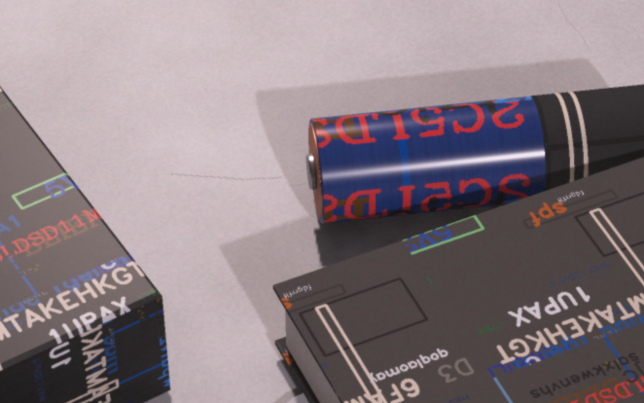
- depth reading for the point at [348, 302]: 16.3 inches
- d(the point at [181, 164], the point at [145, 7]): 1.9 inches
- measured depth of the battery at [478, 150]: 17.4 inches
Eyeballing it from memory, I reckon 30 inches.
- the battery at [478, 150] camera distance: 17.4 inches
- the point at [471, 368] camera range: 15.9 inches
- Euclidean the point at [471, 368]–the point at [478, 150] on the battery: 2.2 inches
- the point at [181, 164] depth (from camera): 18.4 inches
